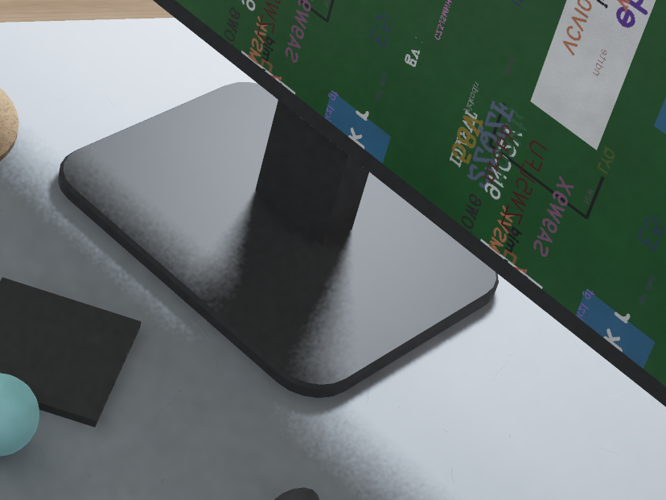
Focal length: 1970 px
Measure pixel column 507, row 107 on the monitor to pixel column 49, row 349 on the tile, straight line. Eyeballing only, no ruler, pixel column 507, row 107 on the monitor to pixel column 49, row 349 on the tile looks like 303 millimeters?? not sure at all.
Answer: Estimated: 265 millimeters.
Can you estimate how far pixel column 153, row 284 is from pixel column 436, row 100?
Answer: roughly 194 millimeters
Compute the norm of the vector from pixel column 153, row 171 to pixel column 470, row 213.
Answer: Approximately 213 millimeters.
